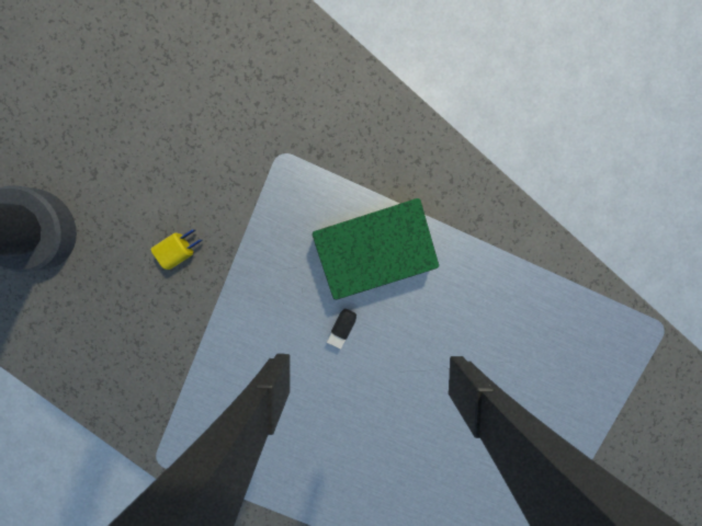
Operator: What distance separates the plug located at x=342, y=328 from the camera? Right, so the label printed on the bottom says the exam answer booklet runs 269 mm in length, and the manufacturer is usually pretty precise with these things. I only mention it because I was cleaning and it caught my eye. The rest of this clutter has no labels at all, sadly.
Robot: ~319 mm.
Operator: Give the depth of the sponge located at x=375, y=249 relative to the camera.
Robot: ~295 mm.
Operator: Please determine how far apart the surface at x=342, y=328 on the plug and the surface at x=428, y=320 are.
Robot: ~99 mm.
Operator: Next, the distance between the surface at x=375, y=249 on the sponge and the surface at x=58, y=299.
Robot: ~362 mm.
